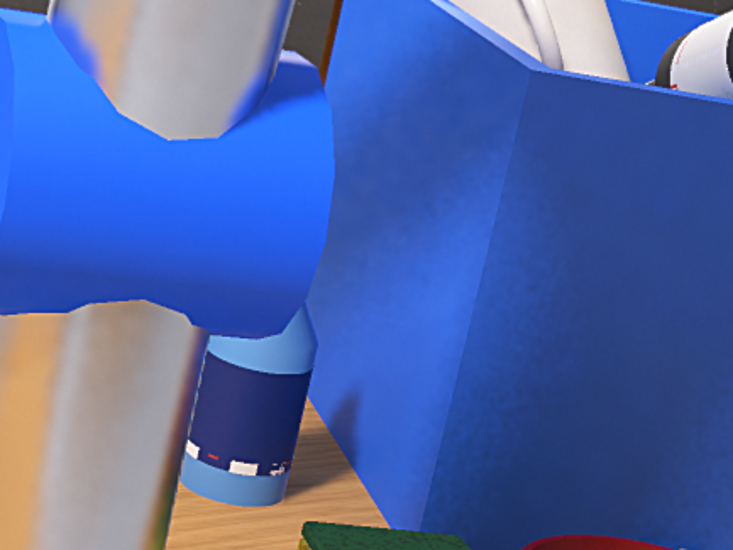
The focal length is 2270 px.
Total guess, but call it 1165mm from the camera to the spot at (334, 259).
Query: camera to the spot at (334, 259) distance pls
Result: 1159mm
